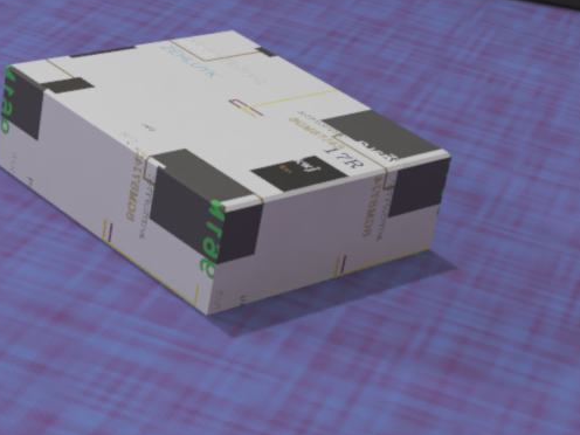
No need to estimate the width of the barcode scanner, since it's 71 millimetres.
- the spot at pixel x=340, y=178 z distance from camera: 402 millimetres
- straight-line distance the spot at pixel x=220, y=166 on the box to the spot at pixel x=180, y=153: 10 millimetres
